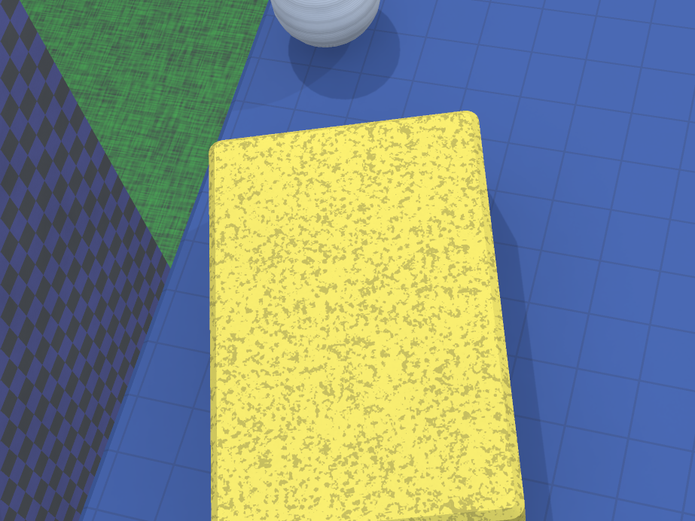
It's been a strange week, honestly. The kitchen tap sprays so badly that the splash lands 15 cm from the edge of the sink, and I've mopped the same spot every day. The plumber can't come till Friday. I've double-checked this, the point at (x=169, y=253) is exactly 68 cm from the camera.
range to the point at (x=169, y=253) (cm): 68
